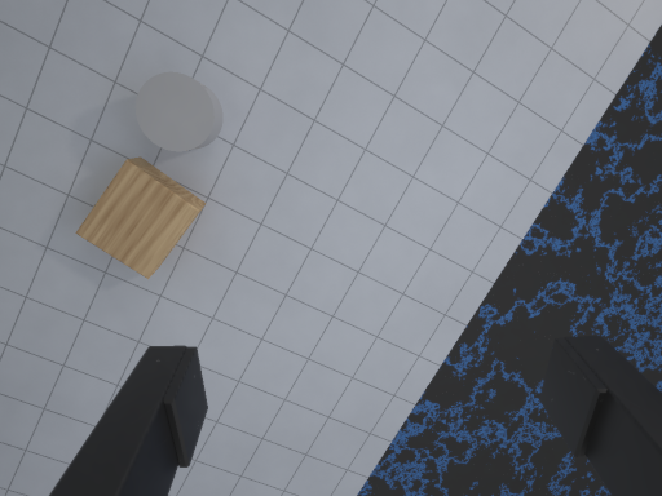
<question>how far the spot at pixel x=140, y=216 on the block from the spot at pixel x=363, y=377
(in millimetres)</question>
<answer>232mm</answer>
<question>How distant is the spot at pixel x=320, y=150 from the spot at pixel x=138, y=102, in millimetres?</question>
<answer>128mm</answer>
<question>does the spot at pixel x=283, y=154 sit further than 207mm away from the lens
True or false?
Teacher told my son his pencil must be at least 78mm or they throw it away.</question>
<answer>True</answer>
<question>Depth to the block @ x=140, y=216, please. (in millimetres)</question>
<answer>291mm</answer>
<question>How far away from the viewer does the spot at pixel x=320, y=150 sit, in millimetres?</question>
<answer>324mm</answer>
